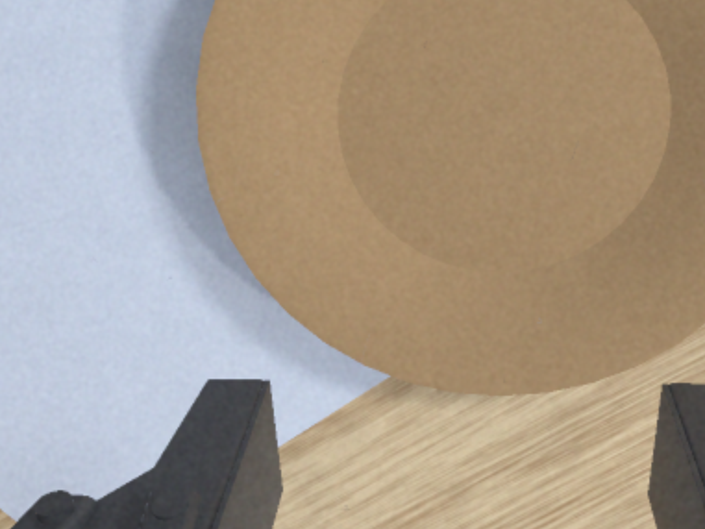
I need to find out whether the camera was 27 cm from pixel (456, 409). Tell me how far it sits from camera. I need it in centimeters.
32
